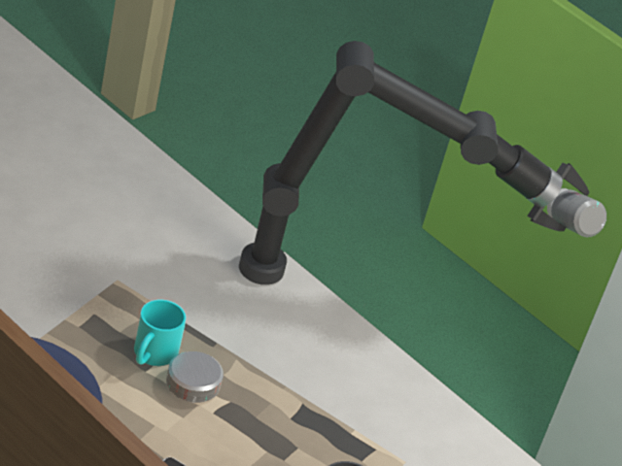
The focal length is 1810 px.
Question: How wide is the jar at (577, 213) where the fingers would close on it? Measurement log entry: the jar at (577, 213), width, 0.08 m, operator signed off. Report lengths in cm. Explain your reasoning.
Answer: Physical size = 8.0 cm (as stated)
There's nothing to calculate: the width is 8.0 cm.
